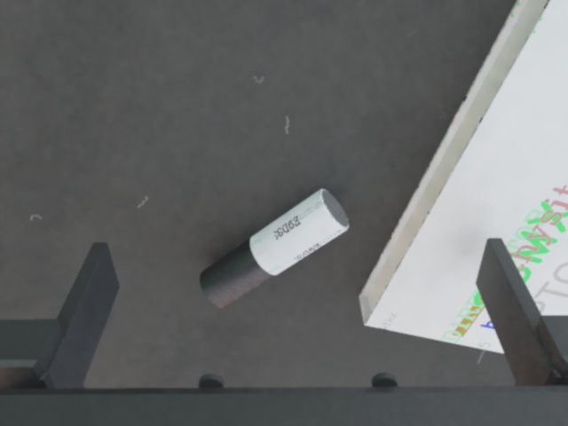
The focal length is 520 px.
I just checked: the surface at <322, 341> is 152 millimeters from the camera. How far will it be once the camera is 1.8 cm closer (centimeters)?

13.4

